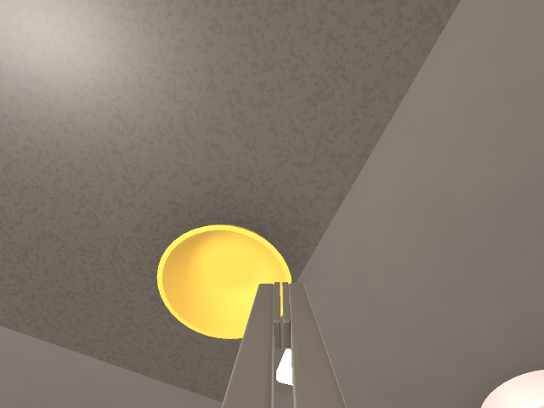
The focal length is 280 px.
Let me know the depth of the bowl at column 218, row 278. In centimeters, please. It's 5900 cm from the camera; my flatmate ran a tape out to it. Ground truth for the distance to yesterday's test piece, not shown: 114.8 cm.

Roughly 19.1 cm. The 5900 cm figure must have the wrong number or unit.

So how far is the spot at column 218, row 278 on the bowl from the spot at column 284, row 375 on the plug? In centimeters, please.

9.3 cm.

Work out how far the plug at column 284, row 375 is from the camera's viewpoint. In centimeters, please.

21.2 cm.

